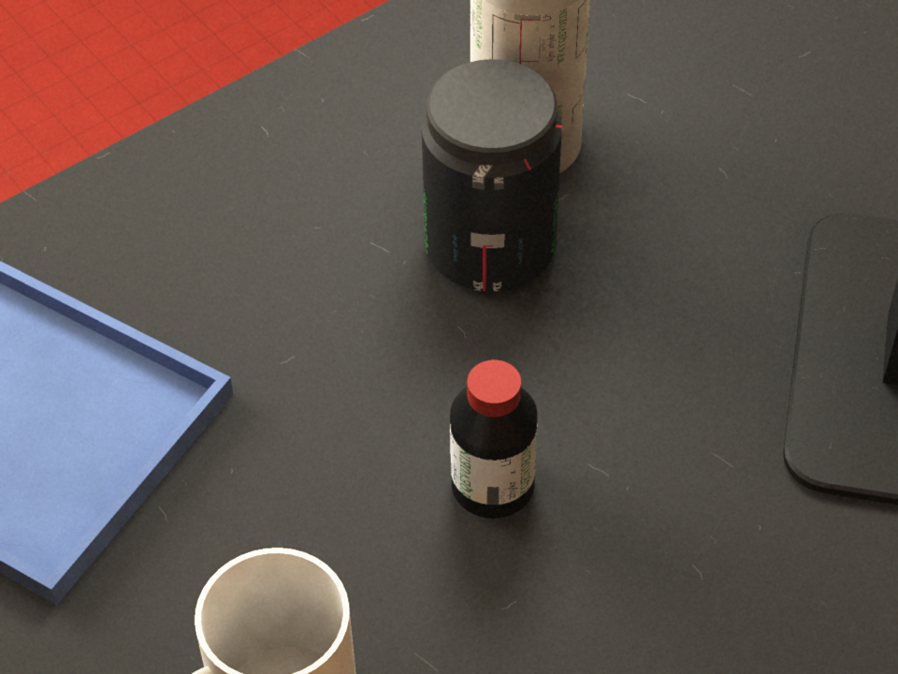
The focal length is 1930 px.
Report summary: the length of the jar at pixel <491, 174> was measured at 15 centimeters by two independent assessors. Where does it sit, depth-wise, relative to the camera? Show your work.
Actual span = 15.0 cm (as stated)
Endpoints: (492, 59), (492, 290)
Span in the image = 290 − 59 = 231 px
Distance = focal length × actual span / span in the image = 1930 × 15.0 / 231 = 125.3 cm
